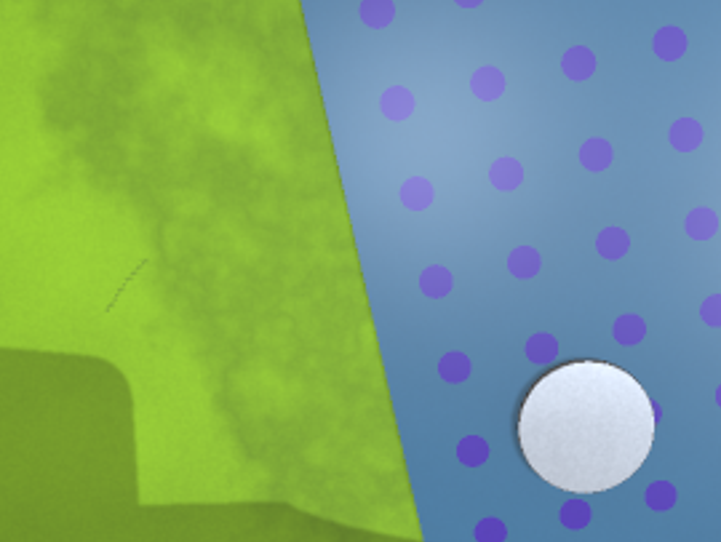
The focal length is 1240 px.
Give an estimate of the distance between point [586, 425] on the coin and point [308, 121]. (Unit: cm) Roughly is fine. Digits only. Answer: 7
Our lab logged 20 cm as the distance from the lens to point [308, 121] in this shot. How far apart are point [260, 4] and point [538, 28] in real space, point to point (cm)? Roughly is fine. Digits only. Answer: 4
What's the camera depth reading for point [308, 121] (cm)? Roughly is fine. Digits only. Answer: 20
